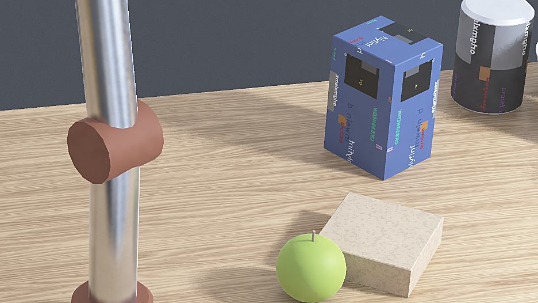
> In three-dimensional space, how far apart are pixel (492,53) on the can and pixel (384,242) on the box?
31 centimetres
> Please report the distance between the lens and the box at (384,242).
155 centimetres
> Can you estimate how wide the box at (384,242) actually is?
10 centimetres
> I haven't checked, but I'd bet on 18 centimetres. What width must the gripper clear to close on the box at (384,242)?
10 centimetres
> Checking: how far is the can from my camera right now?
178 centimetres
